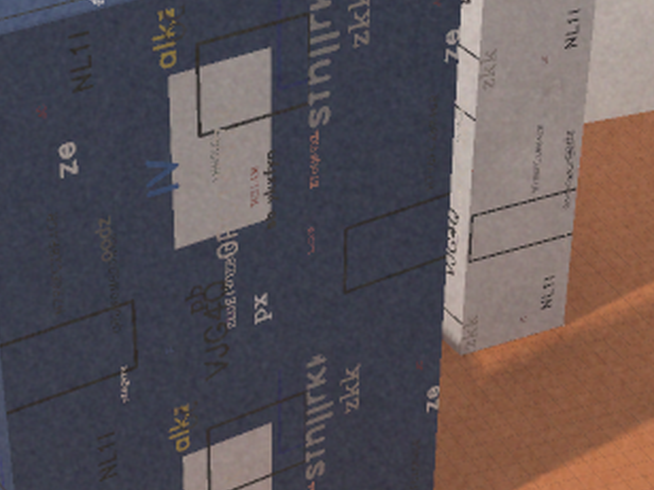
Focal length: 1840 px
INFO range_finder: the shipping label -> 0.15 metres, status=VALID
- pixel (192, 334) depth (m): 0.66
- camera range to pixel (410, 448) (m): 0.759
